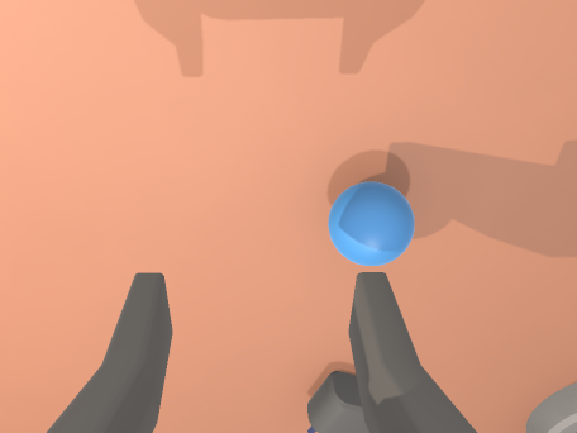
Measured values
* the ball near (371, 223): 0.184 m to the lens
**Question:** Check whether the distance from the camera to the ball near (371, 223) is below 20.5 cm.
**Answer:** Yes.

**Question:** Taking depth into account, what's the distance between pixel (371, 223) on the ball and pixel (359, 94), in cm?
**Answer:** 4.5

